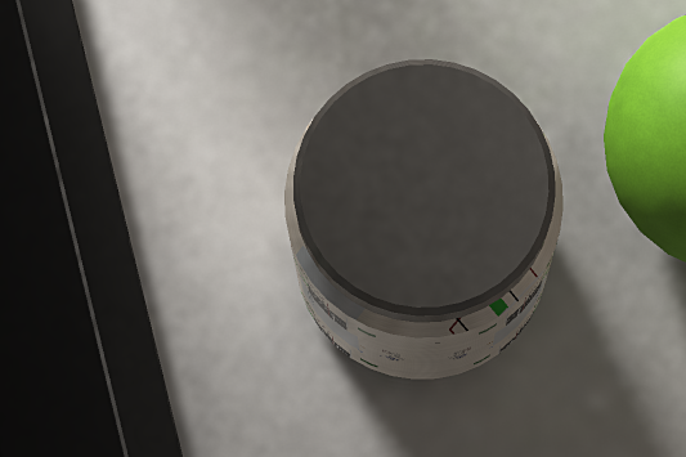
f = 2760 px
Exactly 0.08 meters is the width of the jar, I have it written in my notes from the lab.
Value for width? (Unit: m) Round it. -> The true width of the jar is 0.08 meters.
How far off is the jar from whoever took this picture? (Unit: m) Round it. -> Relative to the camera, the jar sits at a depth of 0.78 meters.
